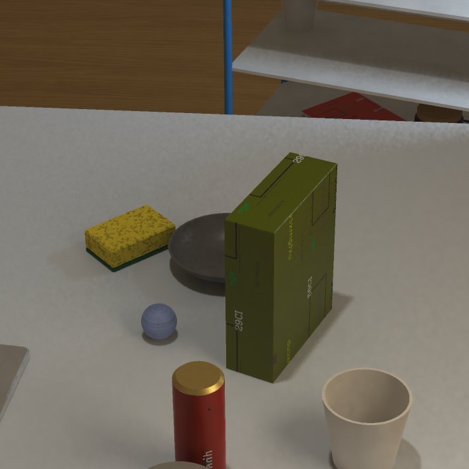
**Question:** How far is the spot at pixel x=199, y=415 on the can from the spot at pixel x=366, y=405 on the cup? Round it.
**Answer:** 0.2 m

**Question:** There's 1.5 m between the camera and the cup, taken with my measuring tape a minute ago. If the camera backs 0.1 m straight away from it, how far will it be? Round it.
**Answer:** 1.6 m

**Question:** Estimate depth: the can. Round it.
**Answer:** 1.4 m

